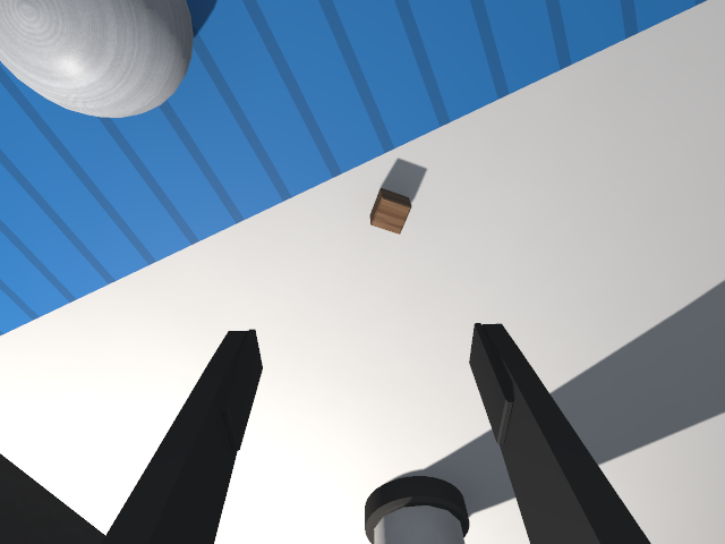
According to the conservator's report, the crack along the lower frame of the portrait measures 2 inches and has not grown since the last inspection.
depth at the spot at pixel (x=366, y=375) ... 11.5 inches
